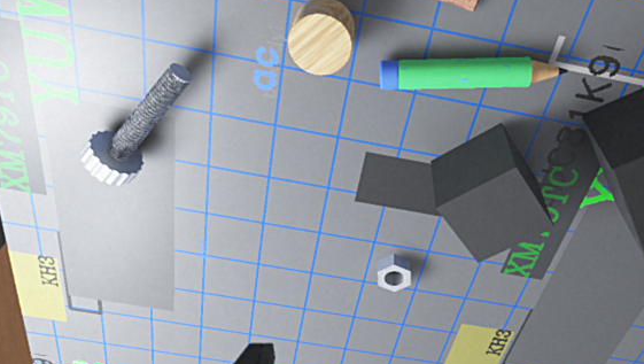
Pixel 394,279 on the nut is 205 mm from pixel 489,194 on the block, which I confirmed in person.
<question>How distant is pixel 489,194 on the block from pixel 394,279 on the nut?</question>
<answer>205 mm</answer>
